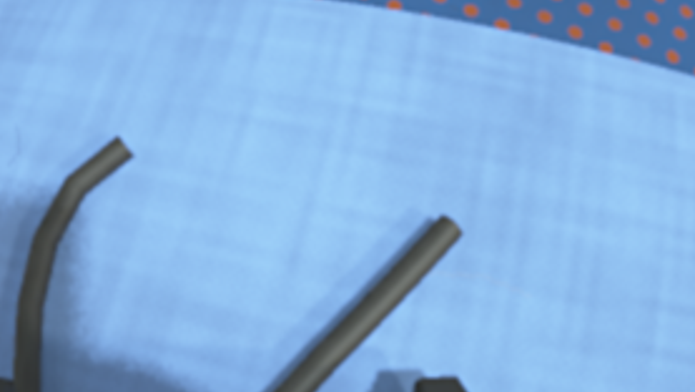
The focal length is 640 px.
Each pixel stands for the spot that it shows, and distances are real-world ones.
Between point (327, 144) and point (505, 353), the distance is 64 mm.
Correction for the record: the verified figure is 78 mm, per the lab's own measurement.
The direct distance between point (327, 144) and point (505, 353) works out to 78 mm.
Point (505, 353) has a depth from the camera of 165 mm.
